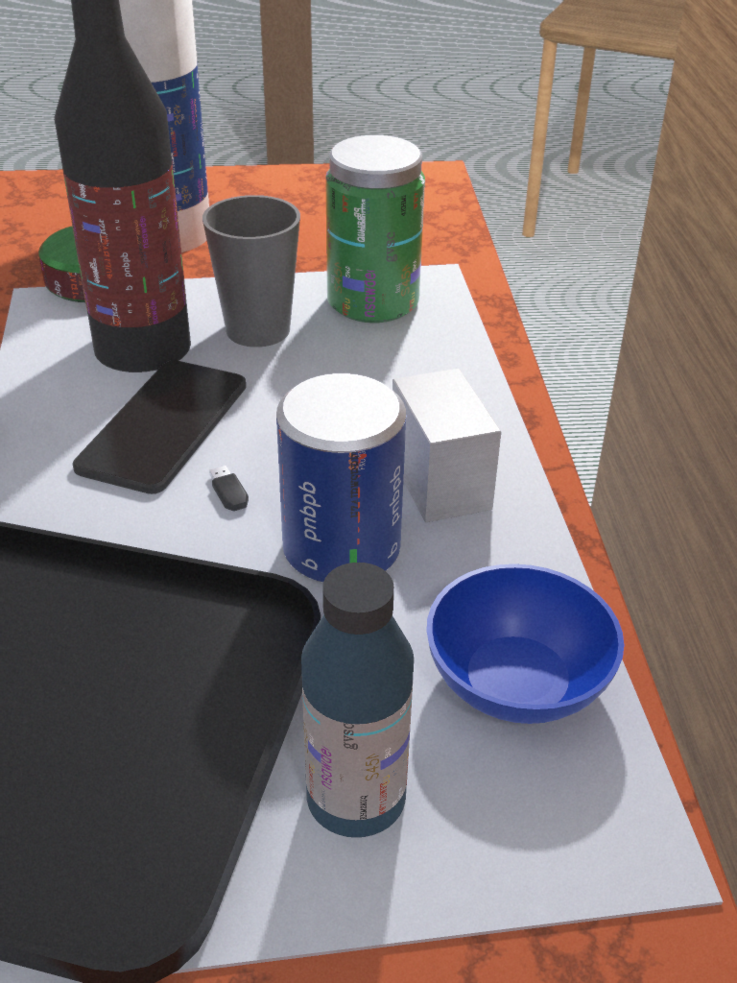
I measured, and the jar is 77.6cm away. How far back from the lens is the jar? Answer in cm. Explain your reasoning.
Distance = 77.6 cm (as stated)
So the depth is 77.6 cm.
